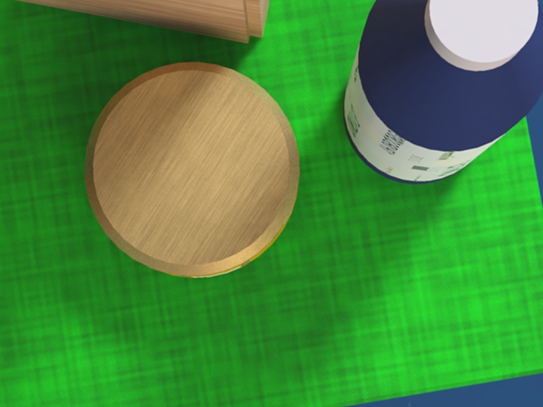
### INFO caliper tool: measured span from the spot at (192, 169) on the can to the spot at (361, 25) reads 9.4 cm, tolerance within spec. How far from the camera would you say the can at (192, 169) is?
around 48.8 cm

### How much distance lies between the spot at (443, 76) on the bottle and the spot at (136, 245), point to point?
around 16 cm

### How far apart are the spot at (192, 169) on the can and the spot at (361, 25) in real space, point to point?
9.4 cm

